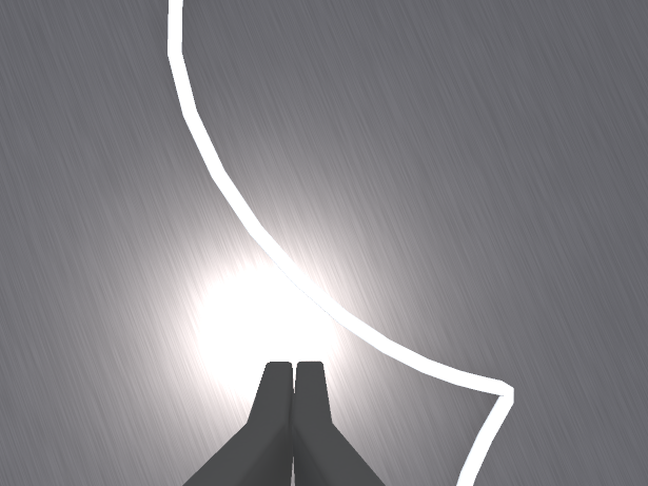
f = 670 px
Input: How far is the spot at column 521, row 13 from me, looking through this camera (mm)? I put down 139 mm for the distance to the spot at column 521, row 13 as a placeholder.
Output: 239 mm
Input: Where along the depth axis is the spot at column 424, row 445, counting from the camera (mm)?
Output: 215 mm
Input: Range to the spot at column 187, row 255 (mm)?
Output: 214 mm
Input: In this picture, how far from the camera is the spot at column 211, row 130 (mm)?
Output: 220 mm
